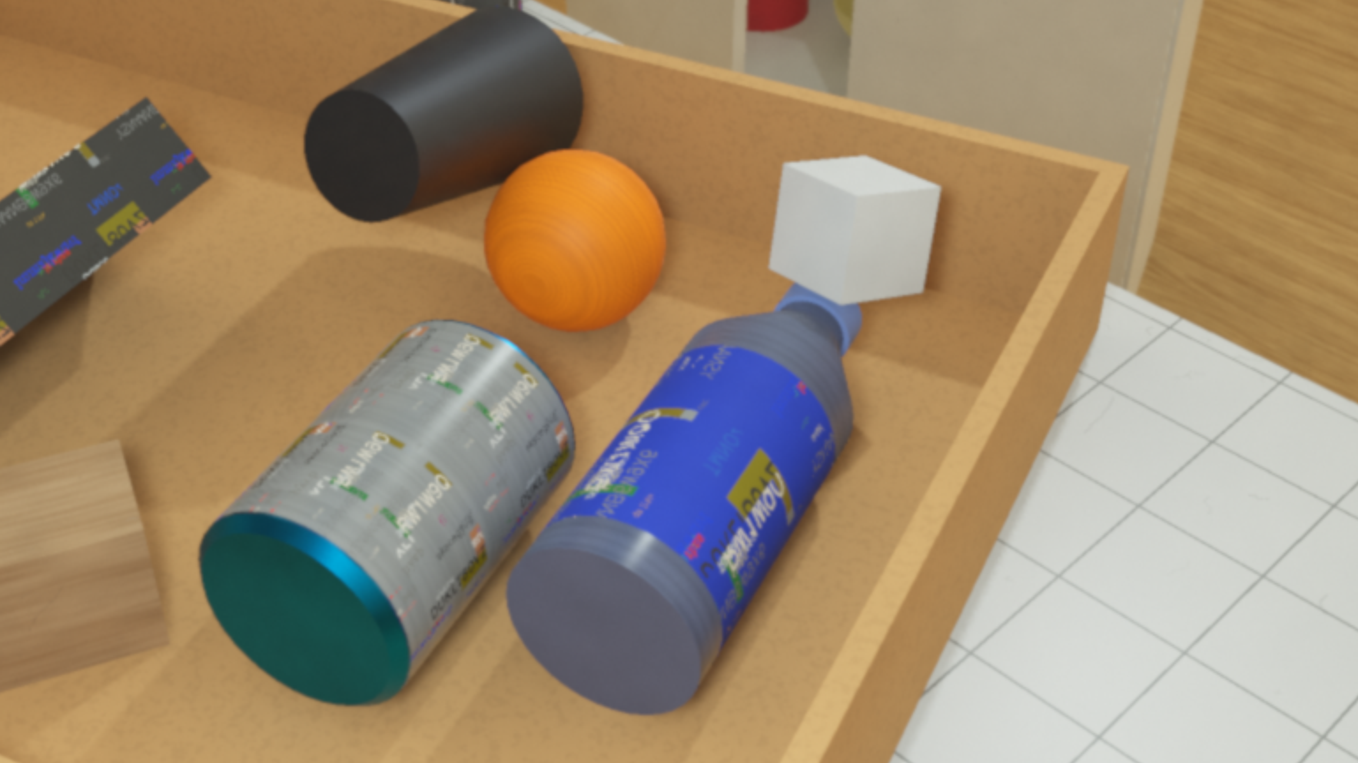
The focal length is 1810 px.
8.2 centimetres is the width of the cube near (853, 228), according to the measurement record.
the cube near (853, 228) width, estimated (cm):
8.2
